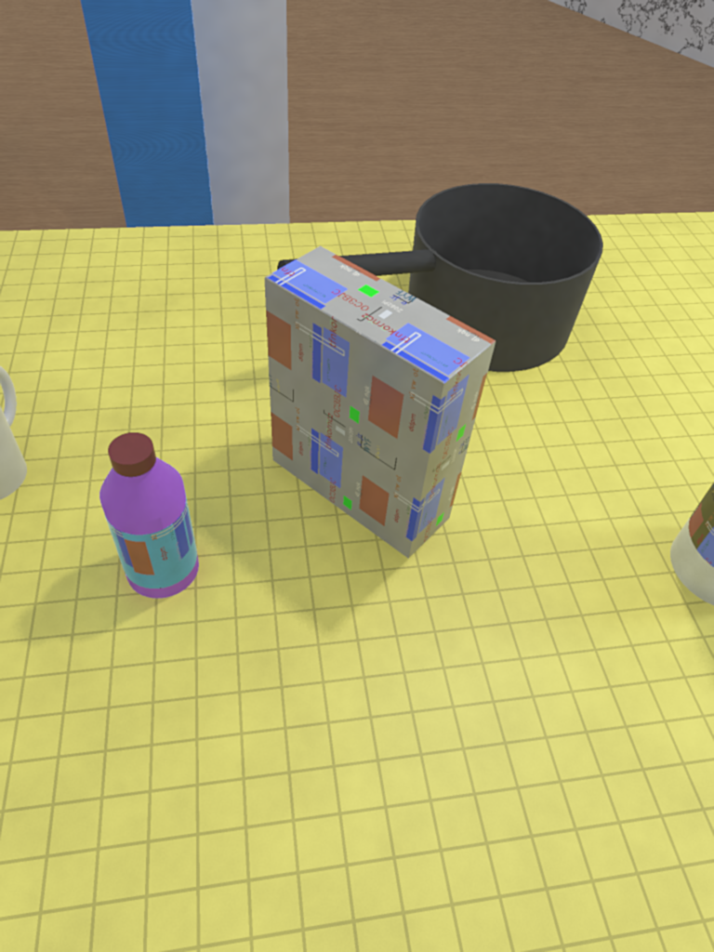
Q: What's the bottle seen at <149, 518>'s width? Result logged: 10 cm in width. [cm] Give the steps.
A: Actual size ≈ 10.0 cm (as stated)
No estimate is needed, so the answer is 10.0 cm.
